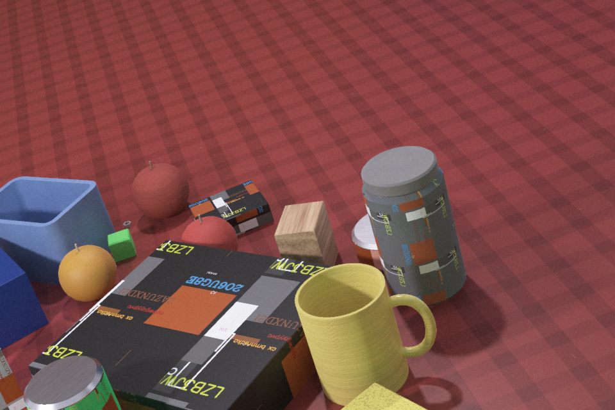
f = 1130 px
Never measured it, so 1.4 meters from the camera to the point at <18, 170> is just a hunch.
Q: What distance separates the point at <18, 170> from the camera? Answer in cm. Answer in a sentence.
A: The range from the camera to the point at <18, 170> is 170.1cm.
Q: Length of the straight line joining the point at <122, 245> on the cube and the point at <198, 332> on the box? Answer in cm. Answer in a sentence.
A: In the real scene, the point at <122, 245> on the cube and the point at <198, 332> on the box are separated by 30.1cm, point to point.
